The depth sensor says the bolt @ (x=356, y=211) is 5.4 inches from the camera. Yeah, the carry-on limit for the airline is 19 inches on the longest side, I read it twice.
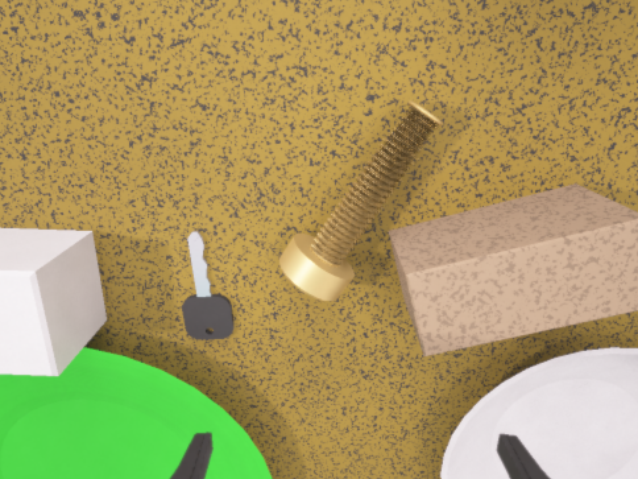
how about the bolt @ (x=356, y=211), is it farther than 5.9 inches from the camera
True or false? False
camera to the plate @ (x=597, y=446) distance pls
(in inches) About 7.3 inches
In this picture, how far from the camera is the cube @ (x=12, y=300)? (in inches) About 5 inches
